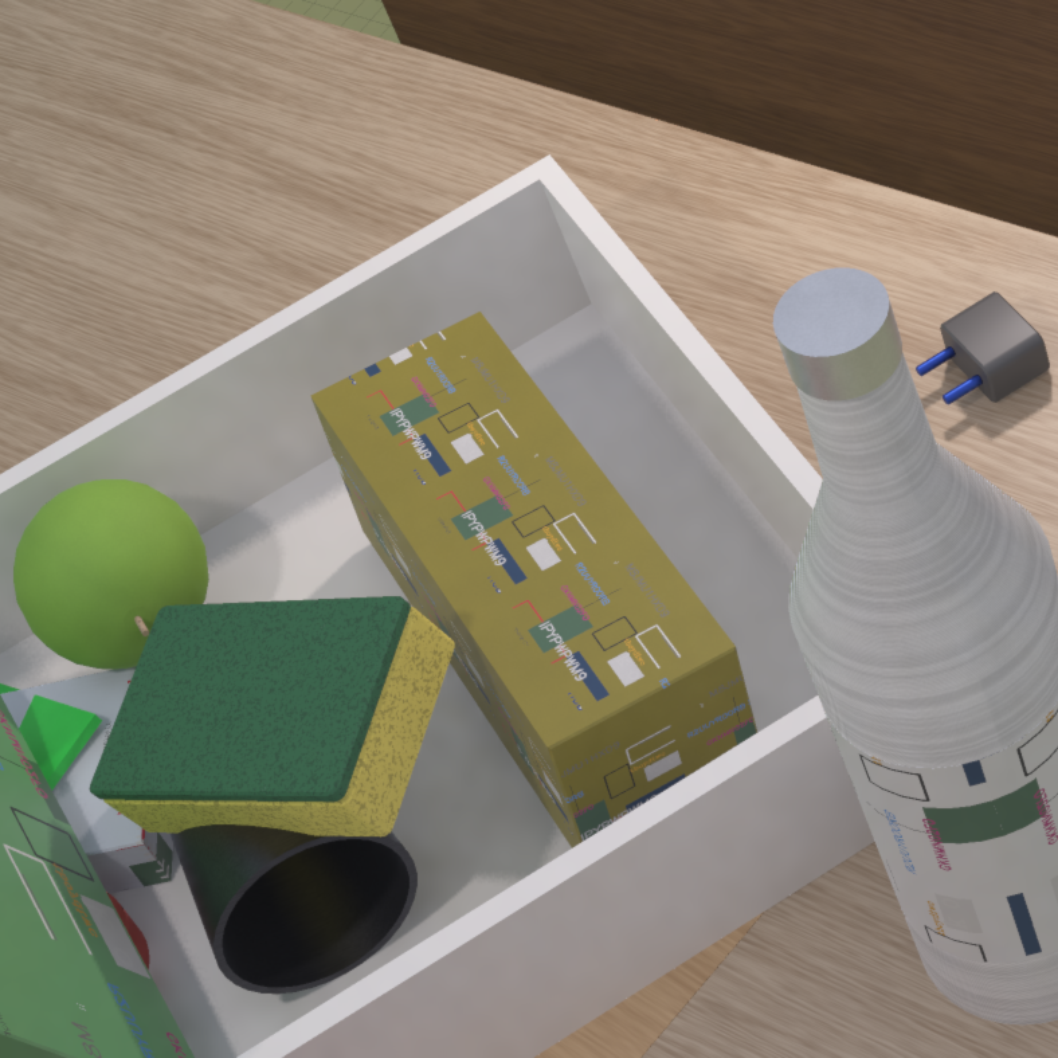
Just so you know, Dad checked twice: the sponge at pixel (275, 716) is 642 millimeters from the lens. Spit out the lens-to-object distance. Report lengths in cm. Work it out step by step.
Depth ≈ 64.2 cm (from the question)
Answer: 64.2 cm
